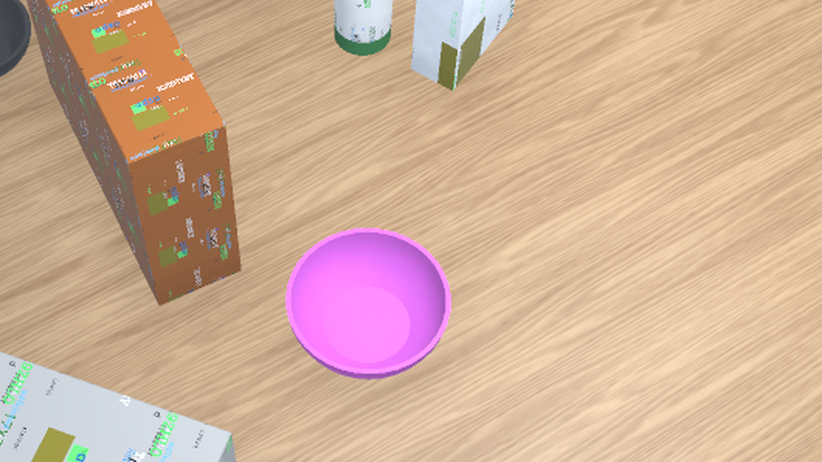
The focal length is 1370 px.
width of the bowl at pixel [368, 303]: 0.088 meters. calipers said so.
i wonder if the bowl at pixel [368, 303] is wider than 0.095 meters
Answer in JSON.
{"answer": false}
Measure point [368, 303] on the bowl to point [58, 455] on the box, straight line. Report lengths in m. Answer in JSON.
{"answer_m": 0.202}
